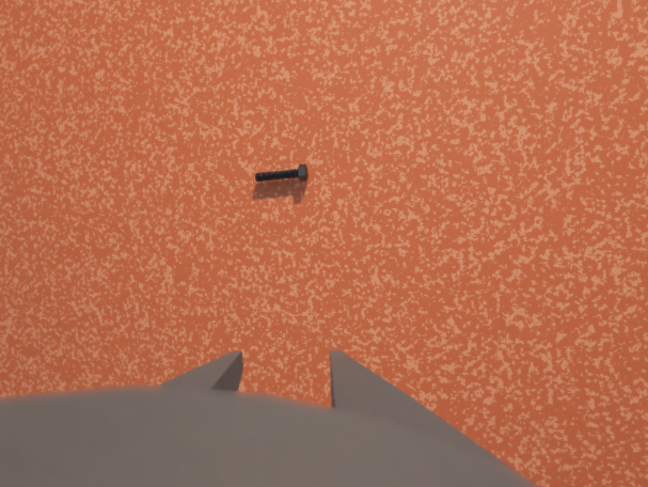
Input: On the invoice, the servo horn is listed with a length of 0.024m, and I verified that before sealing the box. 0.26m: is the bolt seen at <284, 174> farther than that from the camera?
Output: nope
